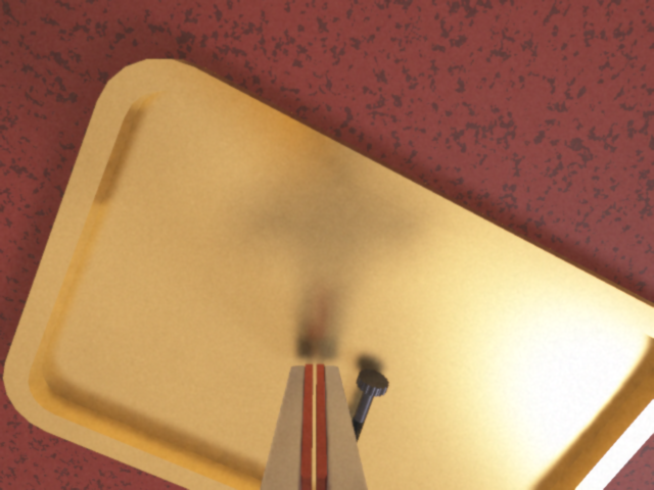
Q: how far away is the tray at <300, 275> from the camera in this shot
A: 15 centimeters.
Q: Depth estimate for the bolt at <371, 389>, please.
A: 15 centimeters.
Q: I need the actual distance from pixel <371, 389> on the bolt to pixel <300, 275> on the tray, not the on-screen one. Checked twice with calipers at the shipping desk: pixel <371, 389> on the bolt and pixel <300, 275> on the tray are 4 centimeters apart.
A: 4 centimeters.
